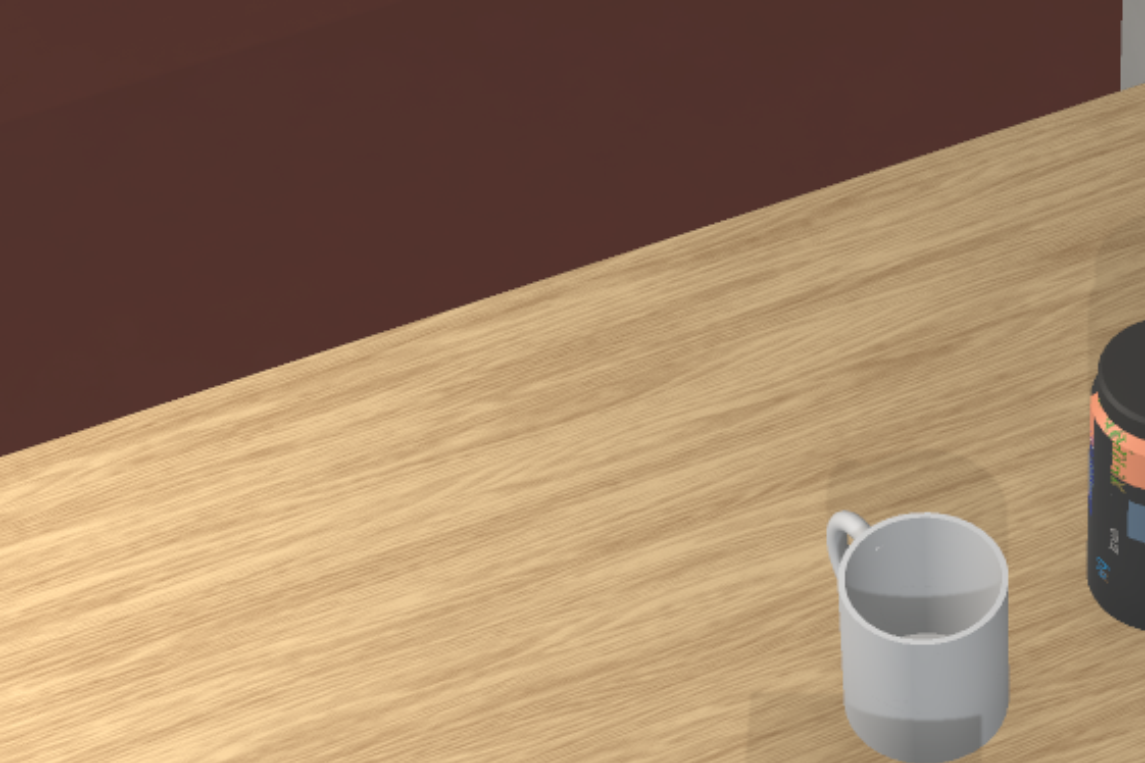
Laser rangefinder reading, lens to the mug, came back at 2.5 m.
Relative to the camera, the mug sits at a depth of 2.5 m.
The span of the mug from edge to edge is 0.1 m.
